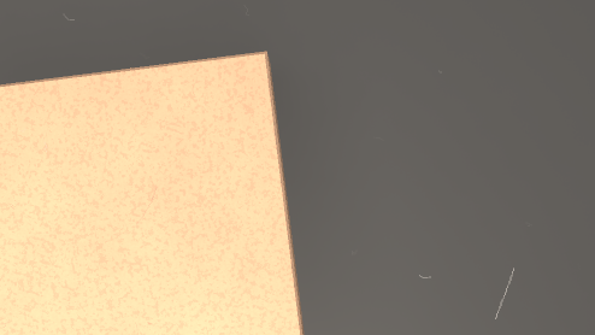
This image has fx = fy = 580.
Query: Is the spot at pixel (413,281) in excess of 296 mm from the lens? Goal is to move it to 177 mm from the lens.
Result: No.
